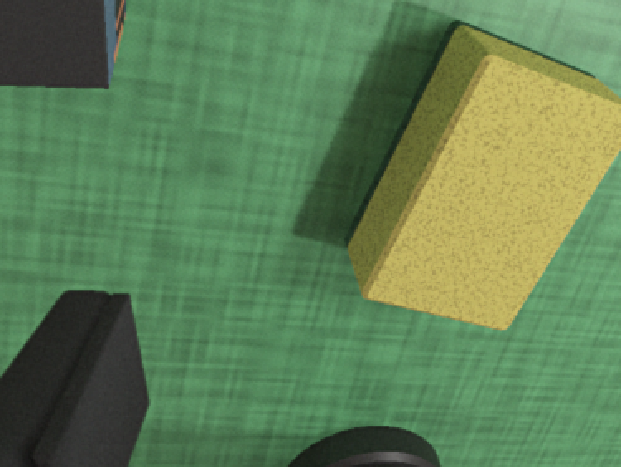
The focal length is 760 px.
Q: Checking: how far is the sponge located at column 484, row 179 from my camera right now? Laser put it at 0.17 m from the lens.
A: 0.17 m
